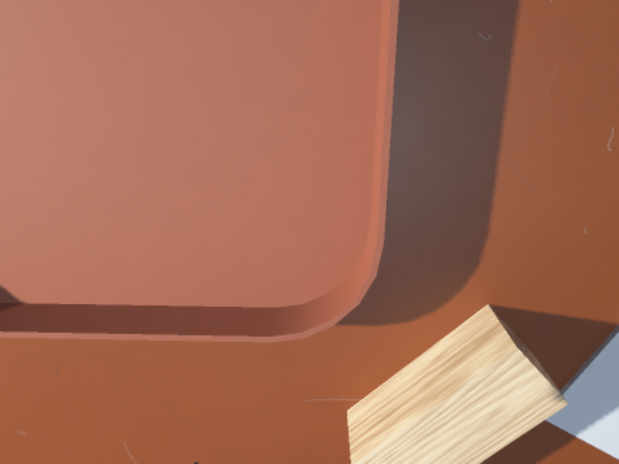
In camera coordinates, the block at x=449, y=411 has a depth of 0.2m.
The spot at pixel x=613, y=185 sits 0.21m from the camera.
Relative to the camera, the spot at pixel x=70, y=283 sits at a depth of 0.23m.
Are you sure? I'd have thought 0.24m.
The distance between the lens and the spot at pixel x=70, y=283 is 0.23m.
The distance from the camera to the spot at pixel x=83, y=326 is 0.21m.
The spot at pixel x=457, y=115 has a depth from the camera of 0.21m.
